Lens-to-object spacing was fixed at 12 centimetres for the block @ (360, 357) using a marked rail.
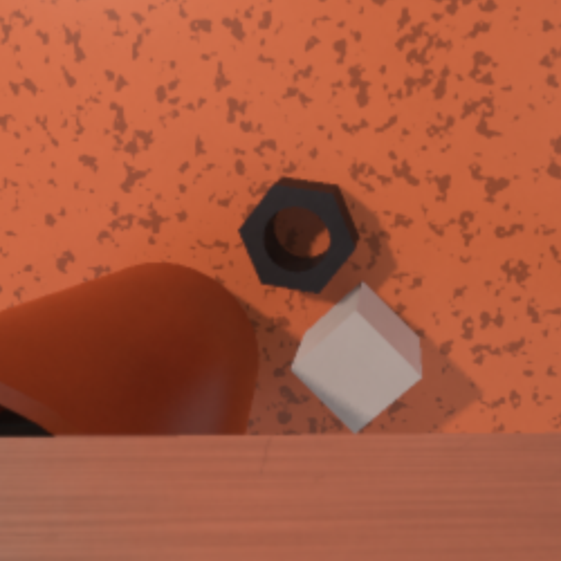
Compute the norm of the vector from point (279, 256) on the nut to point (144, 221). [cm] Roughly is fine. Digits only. 3
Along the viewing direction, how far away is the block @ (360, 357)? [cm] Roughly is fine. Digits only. 12
